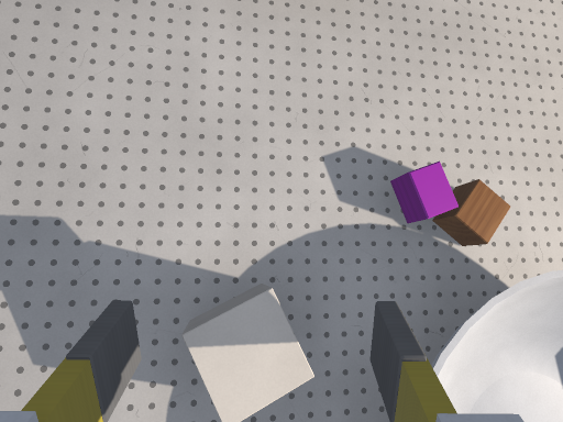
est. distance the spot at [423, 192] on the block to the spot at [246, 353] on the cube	11.1 cm
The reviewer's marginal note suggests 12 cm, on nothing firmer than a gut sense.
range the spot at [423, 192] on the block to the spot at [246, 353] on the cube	11.1 cm
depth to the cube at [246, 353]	12.8 cm
